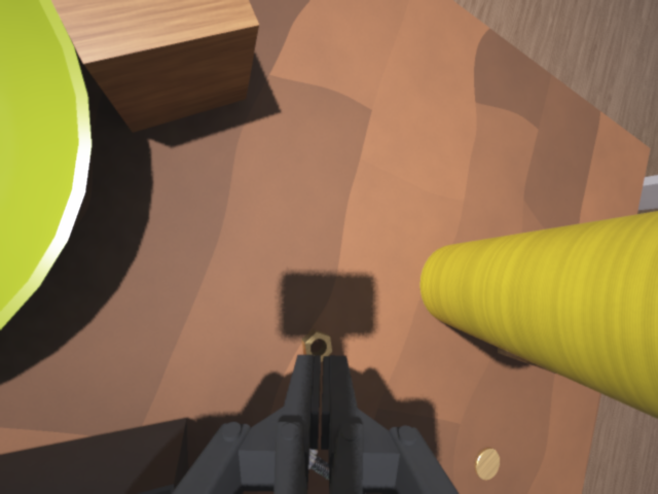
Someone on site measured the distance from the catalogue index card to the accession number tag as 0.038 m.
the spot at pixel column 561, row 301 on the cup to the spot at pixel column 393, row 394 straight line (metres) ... 0.104
